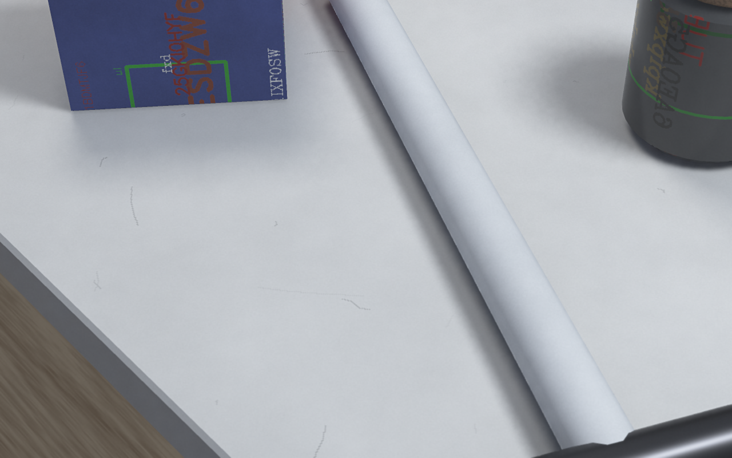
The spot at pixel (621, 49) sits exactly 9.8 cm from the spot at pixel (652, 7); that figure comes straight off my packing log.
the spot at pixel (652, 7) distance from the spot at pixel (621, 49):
9.8 cm
